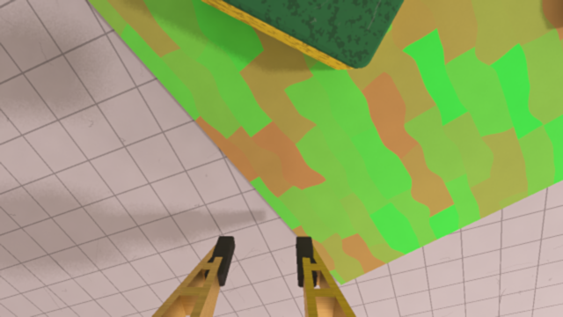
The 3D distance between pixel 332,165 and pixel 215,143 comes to 6cm.
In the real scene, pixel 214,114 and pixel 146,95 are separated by 3.3cm, point to point.
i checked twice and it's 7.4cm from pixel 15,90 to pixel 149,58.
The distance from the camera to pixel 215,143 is 11.2cm.
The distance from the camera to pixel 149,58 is 9.7cm.
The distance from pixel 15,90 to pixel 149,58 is 7.4cm.
